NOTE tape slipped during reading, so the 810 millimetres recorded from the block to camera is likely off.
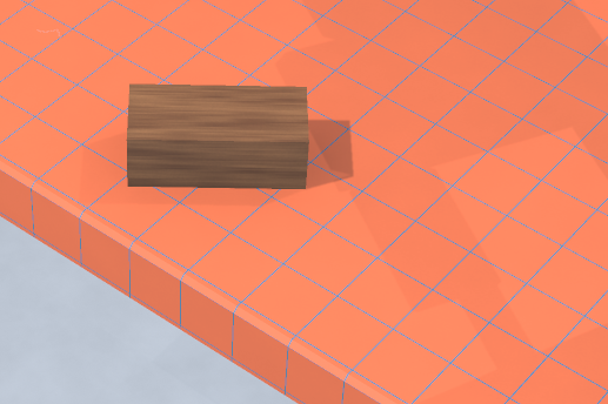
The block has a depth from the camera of 719 millimetres.
